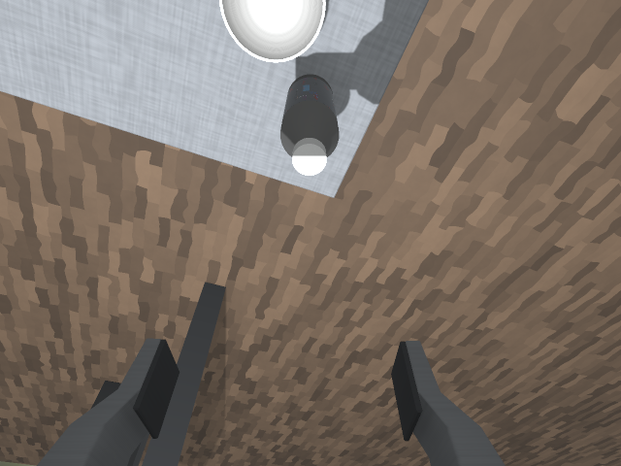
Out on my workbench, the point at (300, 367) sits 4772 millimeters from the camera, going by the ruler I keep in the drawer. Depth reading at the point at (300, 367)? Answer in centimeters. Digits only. 477.2
